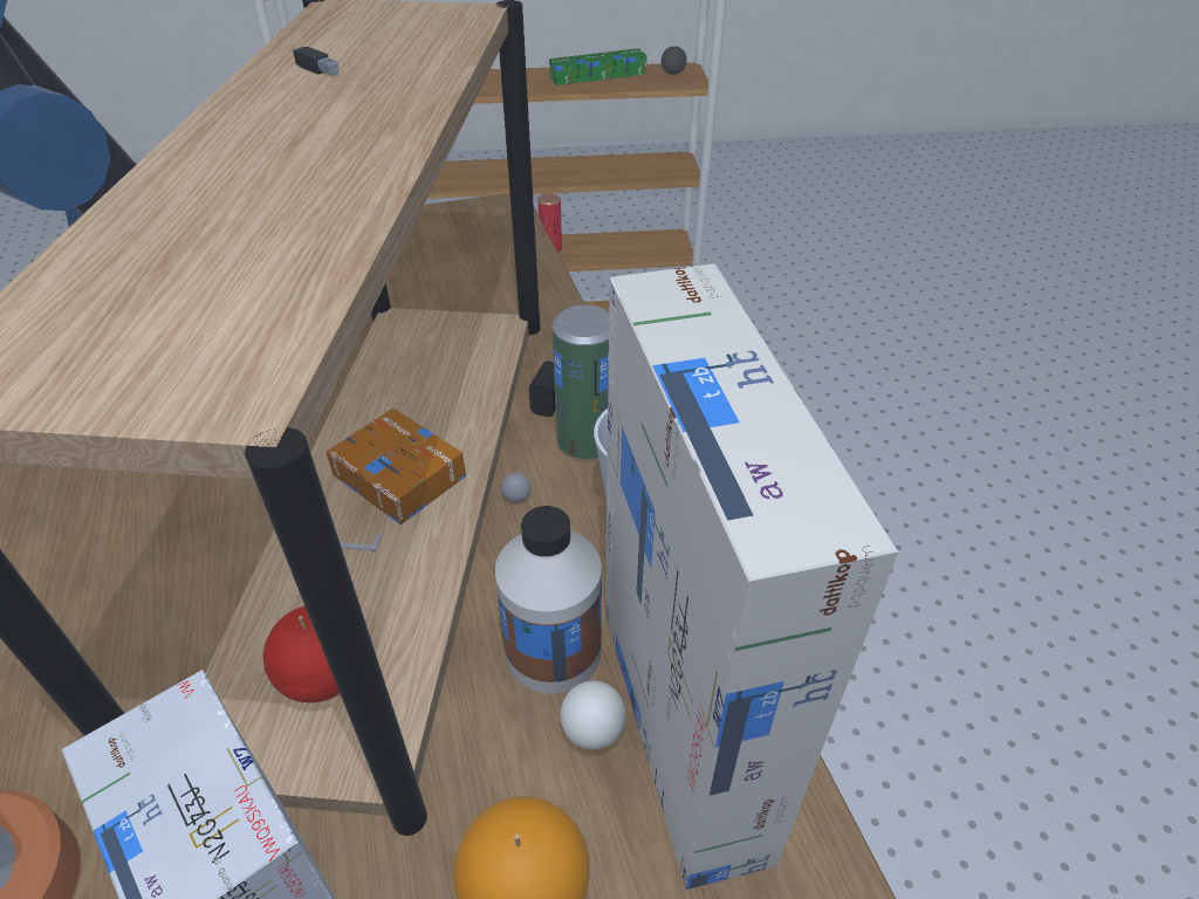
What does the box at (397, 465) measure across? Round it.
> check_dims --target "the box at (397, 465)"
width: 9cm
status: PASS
9cm.
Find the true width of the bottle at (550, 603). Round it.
Approximately 6cm.
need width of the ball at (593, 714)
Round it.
Approximately 4cm.
